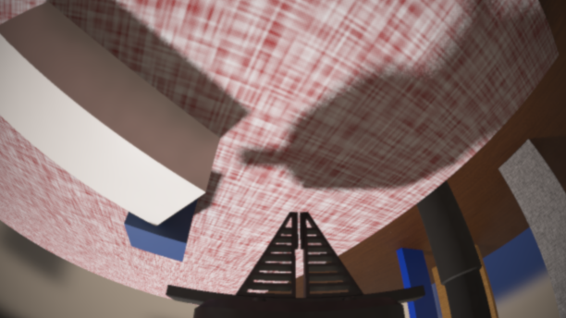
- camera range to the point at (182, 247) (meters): 0.12
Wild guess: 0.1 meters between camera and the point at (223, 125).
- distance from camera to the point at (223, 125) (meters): 0.11
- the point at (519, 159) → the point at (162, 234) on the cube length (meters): 1.78
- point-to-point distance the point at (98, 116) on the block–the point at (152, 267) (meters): 0.3
